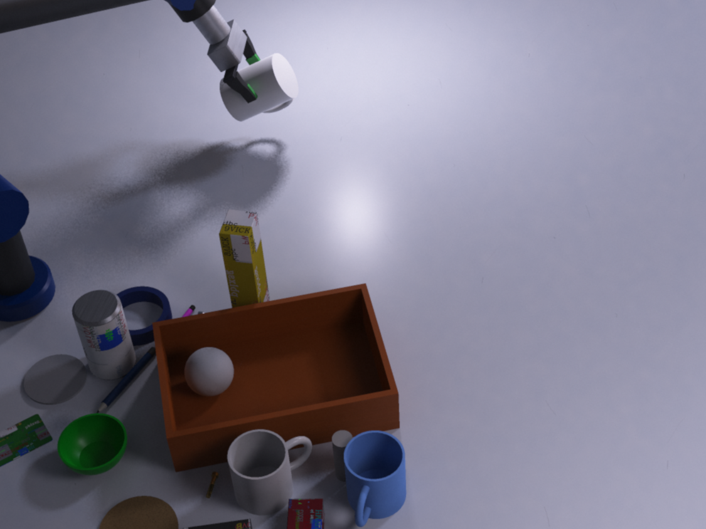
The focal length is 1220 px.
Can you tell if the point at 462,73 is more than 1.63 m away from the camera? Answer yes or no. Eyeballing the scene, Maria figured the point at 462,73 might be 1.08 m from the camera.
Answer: Yes.
